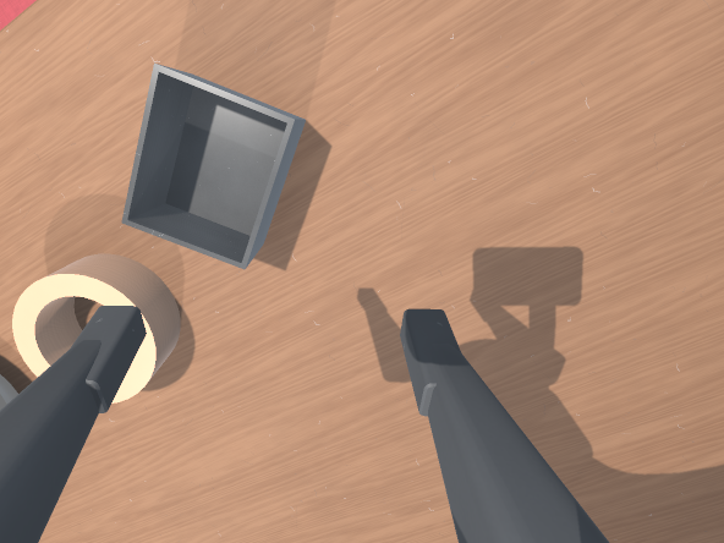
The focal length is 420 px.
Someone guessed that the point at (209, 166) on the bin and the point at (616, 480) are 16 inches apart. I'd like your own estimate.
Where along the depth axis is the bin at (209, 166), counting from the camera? 11.8 inches
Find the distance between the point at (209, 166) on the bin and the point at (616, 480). 17.3 inches
